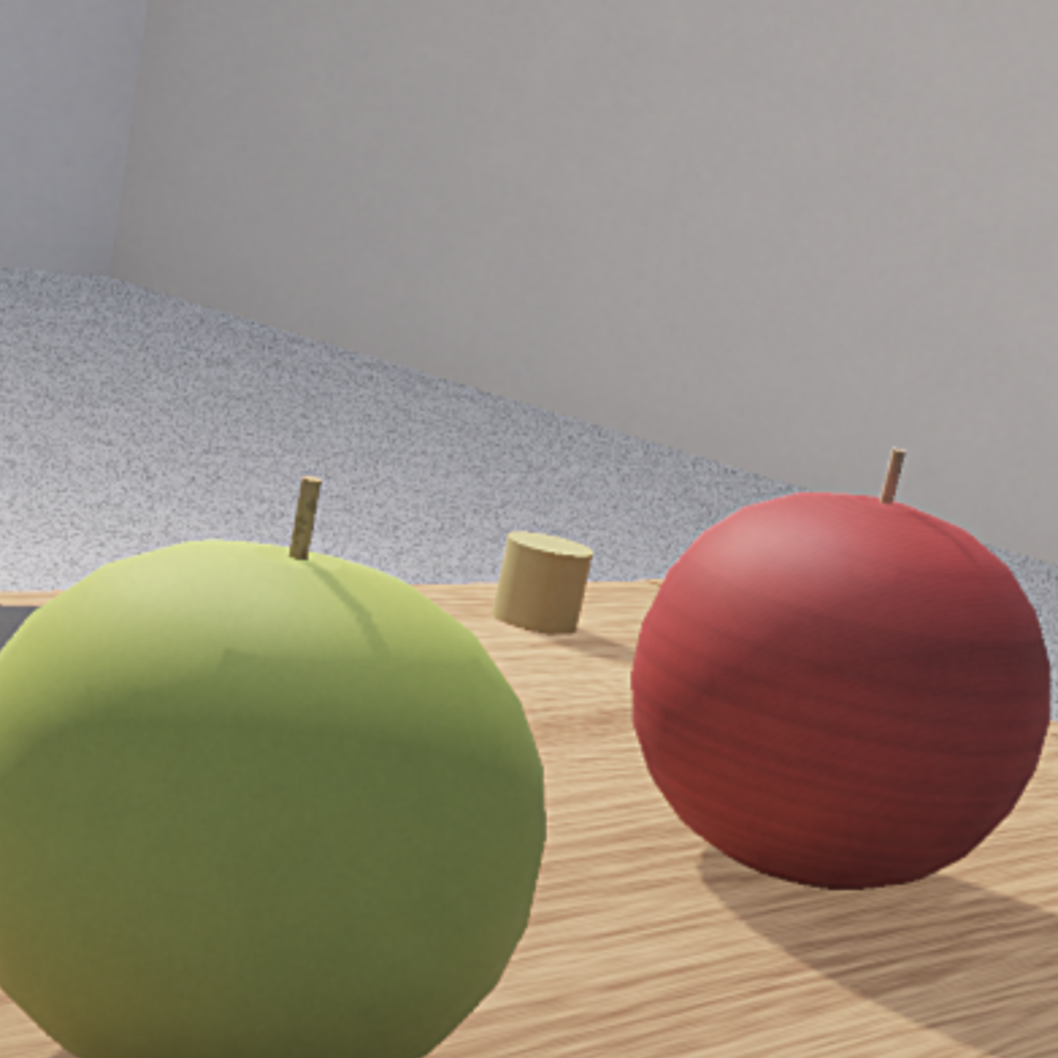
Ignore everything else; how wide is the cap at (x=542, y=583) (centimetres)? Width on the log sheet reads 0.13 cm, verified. That 0.13 cm doesn't fit this picture. I'd estimate 2.1 cm.
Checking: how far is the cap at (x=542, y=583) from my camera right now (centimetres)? 58.6 cm.
